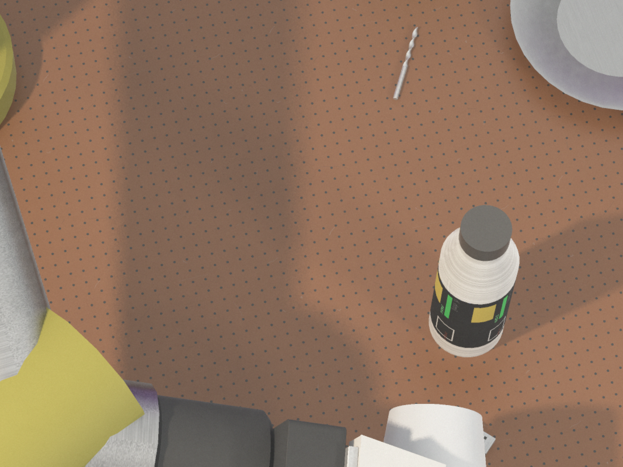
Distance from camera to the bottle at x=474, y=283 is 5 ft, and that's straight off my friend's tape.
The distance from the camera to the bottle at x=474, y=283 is 5 ft.
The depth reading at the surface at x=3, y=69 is 5 ft.
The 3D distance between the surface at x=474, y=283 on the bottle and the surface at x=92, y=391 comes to 1 ft.
